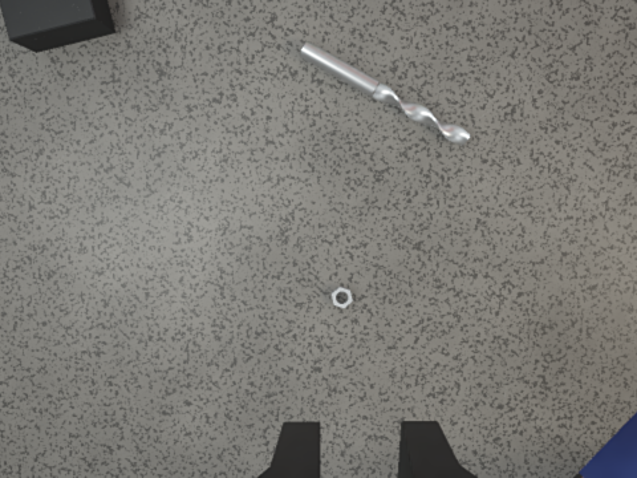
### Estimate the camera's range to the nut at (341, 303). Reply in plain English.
Close to 13.5 inches.

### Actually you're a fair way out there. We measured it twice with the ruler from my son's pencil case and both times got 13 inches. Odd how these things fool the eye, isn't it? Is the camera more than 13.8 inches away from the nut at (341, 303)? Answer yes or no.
No.

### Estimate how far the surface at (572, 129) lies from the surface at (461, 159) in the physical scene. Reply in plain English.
2.9 inches

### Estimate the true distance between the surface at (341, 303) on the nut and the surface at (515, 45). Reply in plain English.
Straight line: 7.8 inches.

